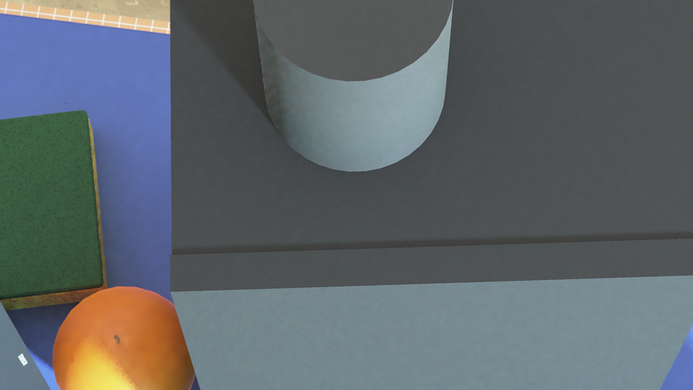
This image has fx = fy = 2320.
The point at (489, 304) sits 0.801 metres from the camera.
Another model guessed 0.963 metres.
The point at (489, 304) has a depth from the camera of 0.801 metres.
